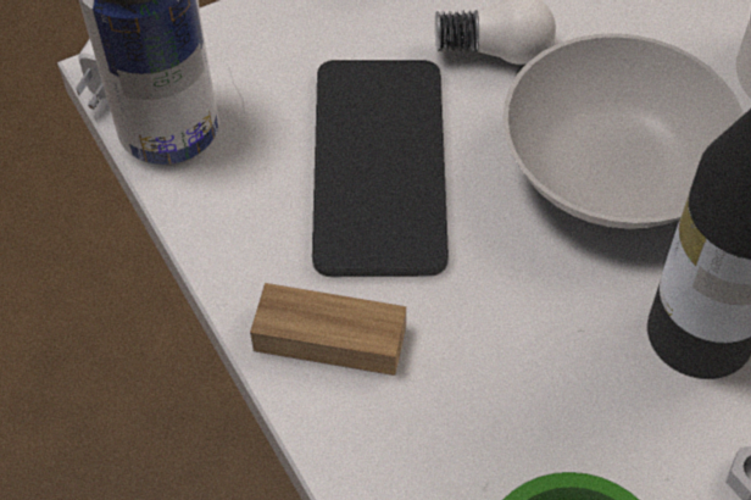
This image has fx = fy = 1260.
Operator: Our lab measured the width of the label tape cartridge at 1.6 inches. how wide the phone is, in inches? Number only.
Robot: 3
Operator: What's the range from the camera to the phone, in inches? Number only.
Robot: 29.2
